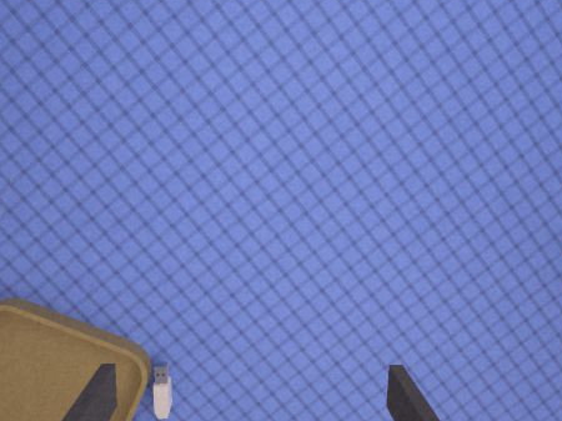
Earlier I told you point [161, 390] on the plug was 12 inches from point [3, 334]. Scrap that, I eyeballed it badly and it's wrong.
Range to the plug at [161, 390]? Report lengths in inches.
Along the camera's viewing axis, the plug at [161, 390] is 10.9 inches out.
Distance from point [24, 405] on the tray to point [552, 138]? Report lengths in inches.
From point [24, 405] on the tray to point [552, 138] it is 15.3 inches.
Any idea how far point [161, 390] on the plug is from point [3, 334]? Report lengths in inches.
Point [161, 390] on the plug and point [3, 334] are 4.3 inches apart.
